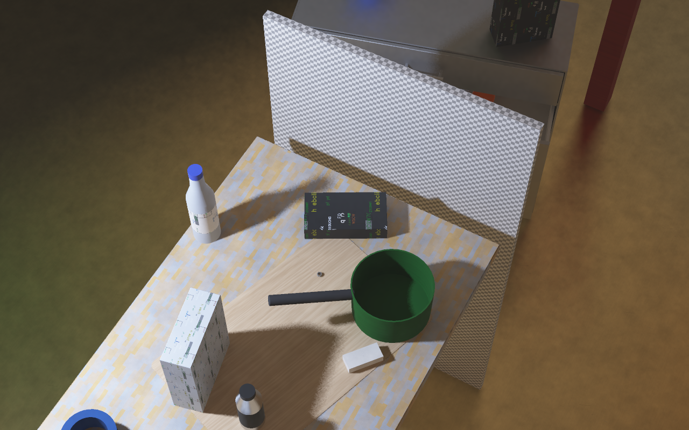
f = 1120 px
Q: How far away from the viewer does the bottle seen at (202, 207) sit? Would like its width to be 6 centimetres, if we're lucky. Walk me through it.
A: Physical span: about 5.8 cm
Endpoints: (187, 206), (215, 200)
Span in the image = sqrt((215 - 187)^2 + (206 - 200)^2) = 29 px
Depth = focal length * physical span / span in the image = 1120 * 5.8 / 29 = 224.0 cm
